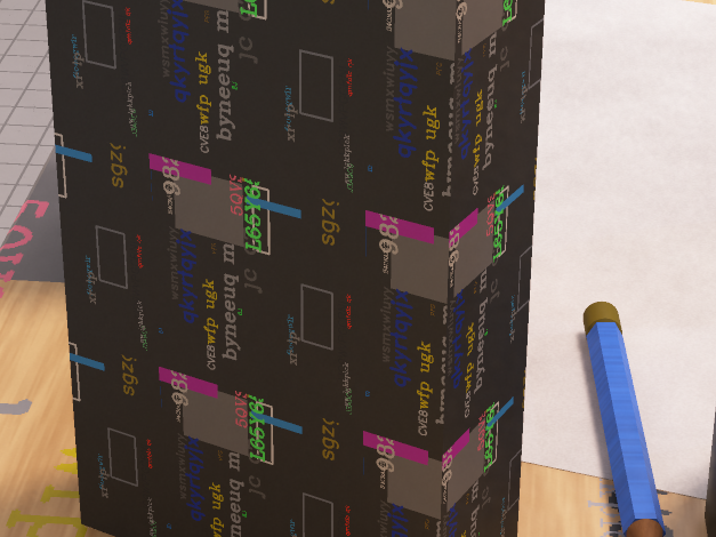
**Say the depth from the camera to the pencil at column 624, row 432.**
~49.6 cm

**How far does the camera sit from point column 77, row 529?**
~47.7 cm

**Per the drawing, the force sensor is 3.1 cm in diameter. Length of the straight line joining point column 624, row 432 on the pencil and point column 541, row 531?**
~3.6 cm

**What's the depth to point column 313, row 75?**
~39 cm

